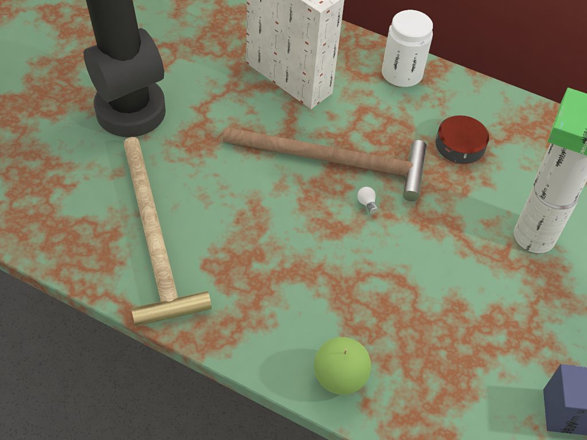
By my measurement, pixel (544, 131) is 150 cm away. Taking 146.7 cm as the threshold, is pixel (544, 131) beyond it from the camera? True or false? True
